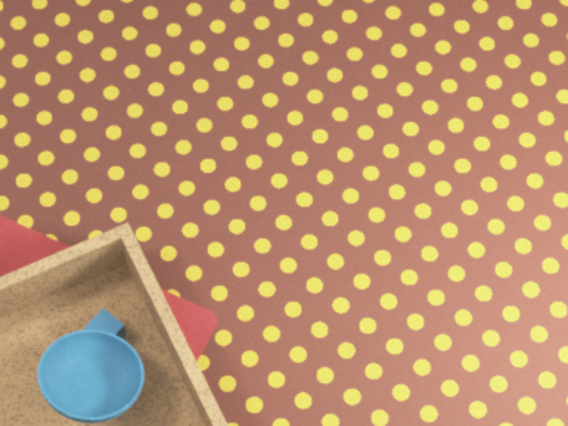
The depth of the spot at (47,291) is 1.62 m.
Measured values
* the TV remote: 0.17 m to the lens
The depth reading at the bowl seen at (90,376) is 1.57 m.
